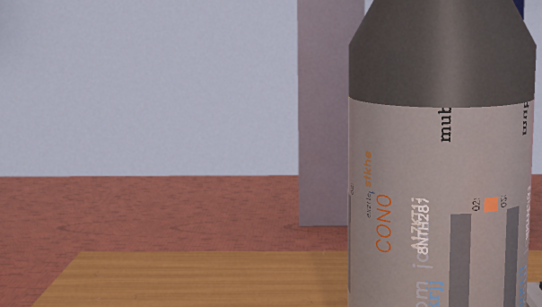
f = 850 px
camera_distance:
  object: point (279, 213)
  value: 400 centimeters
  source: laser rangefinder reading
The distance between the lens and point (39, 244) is 356 centimeters.
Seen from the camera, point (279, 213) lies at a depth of 400 centimeters.
